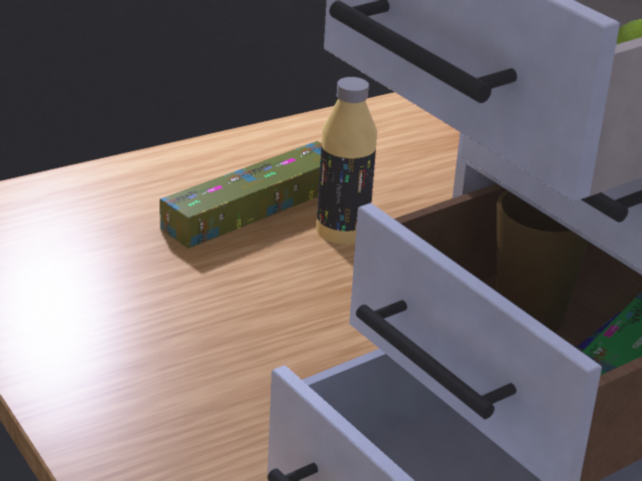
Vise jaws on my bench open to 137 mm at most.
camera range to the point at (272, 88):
3599 mm.
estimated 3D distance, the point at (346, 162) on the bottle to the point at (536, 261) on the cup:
377 mm.
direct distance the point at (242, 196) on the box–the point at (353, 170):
120 mm.
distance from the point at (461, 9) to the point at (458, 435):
453 mm.
